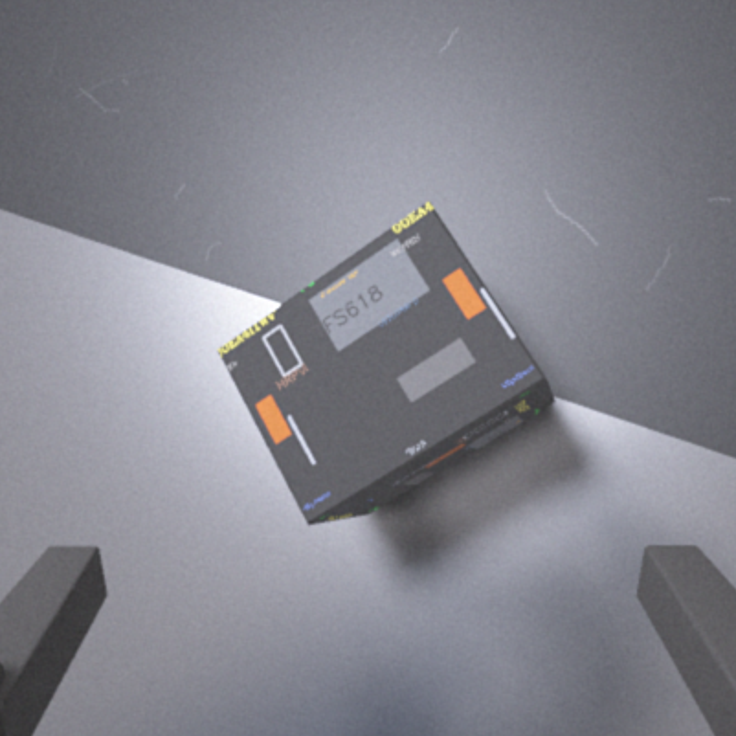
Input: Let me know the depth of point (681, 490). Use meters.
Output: 0.209 m
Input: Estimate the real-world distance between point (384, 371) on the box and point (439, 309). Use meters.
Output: 0.021 m
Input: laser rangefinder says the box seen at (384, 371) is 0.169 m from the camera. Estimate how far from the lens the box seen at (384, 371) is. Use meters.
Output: 0.169 m
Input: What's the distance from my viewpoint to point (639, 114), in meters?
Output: 0.213 m
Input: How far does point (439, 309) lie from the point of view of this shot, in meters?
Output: 0.167 m
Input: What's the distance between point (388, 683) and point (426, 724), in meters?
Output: 0.016 m
